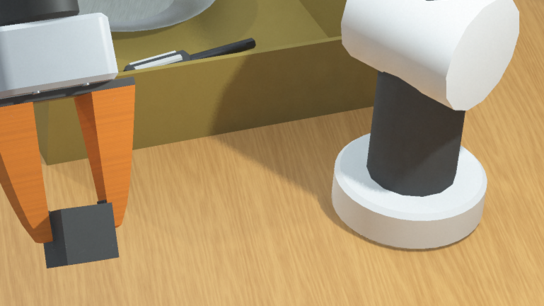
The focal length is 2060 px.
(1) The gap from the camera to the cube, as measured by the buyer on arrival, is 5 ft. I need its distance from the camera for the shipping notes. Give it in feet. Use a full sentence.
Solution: Seen from the camera, the cube lies at a depth of 5 ft.
